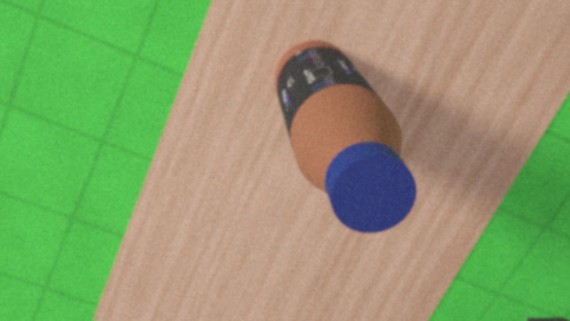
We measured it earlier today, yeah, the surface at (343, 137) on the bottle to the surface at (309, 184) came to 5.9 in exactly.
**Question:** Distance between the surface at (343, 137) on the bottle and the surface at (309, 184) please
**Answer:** The 3D distance between the surface at (343, 137) on the bottle and the surface at (309, 184) comes to 5.9 in.

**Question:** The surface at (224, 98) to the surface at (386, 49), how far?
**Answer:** The distance from the surface at (224, 98) to the surface at (386, 49) is 3.9 in.

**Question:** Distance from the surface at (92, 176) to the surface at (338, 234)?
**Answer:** Between the surface at (338, 234) and the surface at (92, 176), the distance is 6.3 in.

